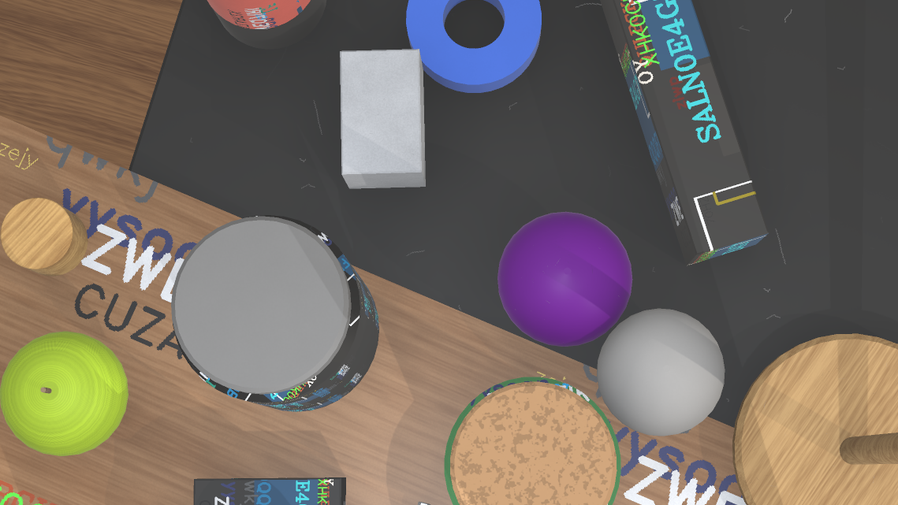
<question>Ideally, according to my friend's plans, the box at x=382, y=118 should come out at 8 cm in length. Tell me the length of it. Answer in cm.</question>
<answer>6.9 cm.</answer>
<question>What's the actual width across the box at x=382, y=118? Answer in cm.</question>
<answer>4.1 cm.</answer>
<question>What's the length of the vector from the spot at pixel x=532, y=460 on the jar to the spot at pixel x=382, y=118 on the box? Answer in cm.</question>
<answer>20 cm.</answer>
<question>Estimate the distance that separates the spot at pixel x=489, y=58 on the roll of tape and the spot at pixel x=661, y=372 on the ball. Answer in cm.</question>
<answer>18.8 cm.</answer>
